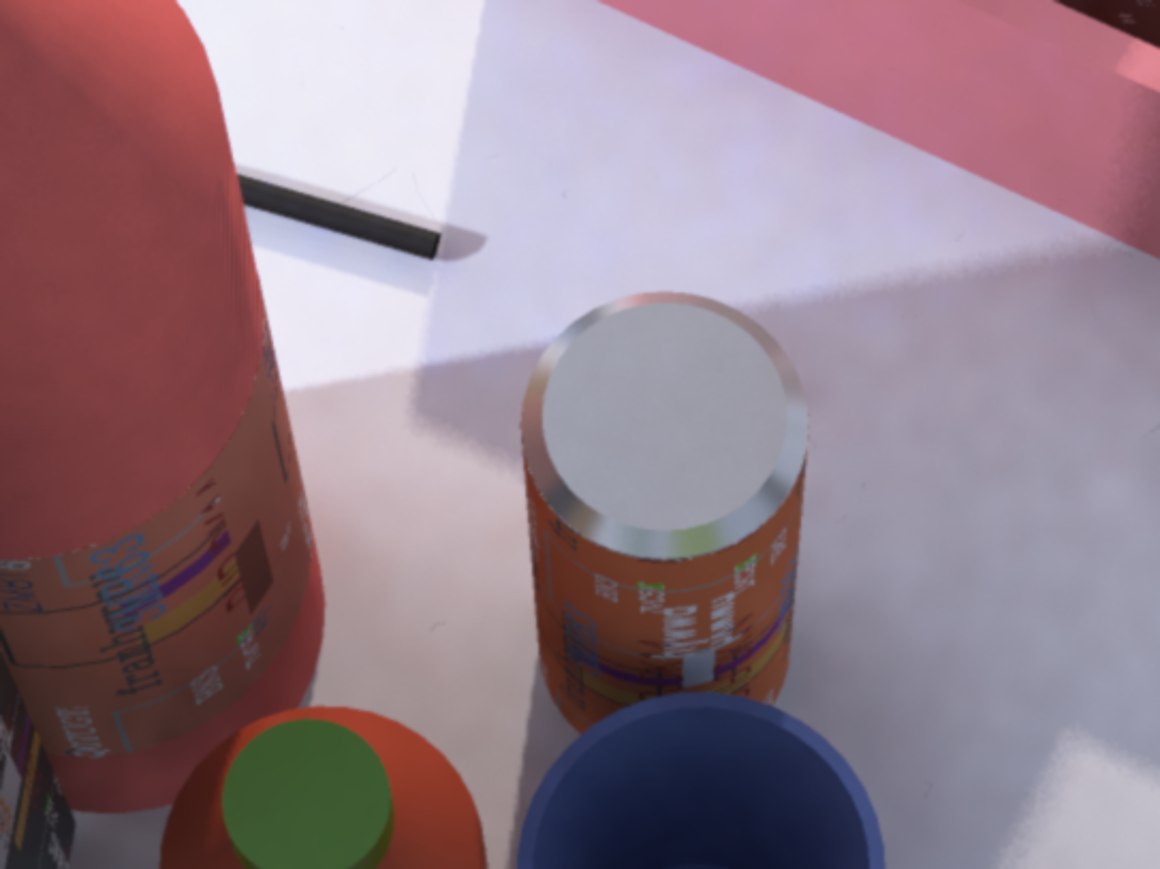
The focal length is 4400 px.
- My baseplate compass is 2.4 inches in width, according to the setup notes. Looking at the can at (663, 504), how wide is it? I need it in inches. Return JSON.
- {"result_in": 2.1}
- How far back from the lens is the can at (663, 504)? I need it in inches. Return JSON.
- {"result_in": 31.5}
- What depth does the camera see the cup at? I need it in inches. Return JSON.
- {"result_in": 35.9}
